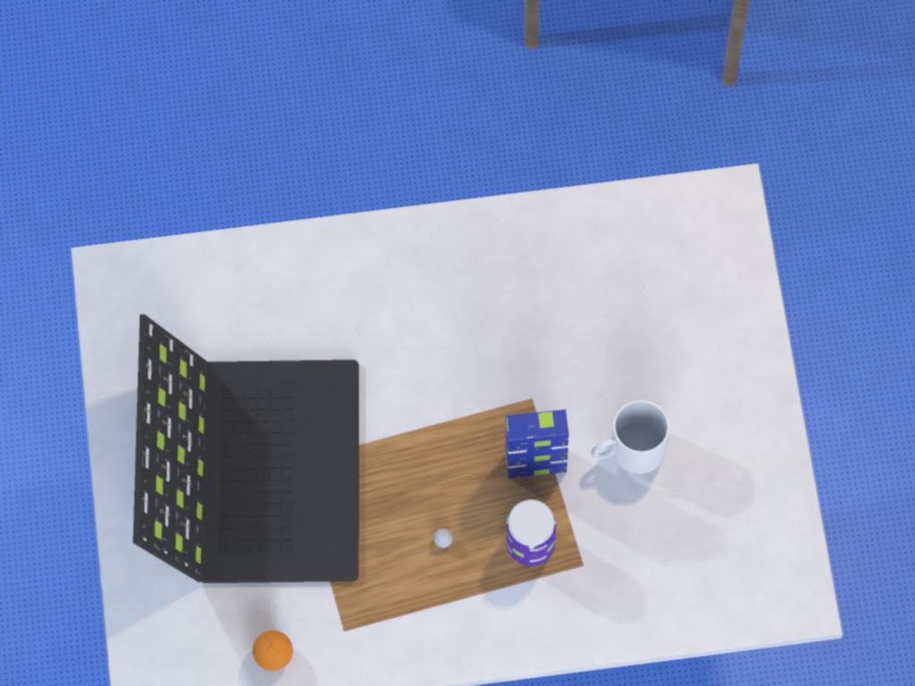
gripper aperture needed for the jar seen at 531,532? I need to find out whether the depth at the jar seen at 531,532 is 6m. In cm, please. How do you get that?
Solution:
Distance ≈ 448.5 cm
Opposite edges: (507, 532), (555, 532)
Size in the image = 555 - 507 = 48 px
Focal length ≈ 3040 px
True size = distance * size in the image / focal length = 448.5 * 48 / 3040 = 7.1 cm
